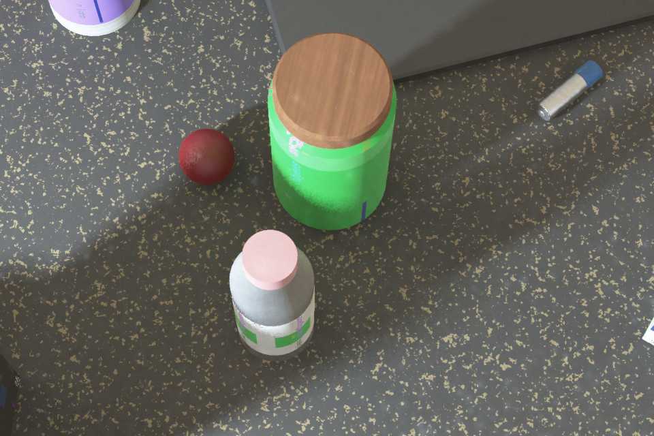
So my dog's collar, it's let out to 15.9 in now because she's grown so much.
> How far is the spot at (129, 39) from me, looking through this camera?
It's about 36.1 in away.
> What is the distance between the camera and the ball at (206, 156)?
Roughly 33.4 in.
